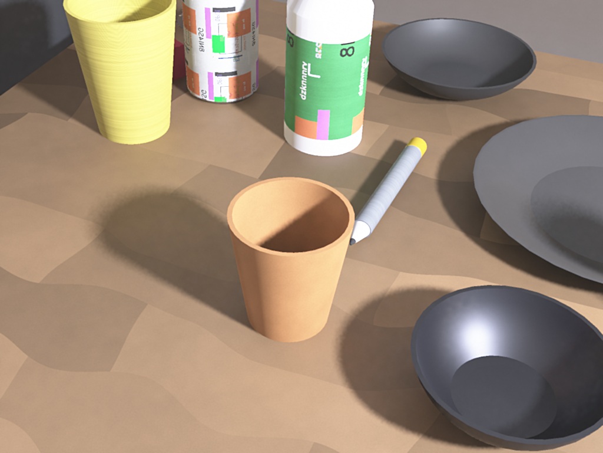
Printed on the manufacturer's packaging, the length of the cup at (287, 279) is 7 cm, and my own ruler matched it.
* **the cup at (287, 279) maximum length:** 7 cm
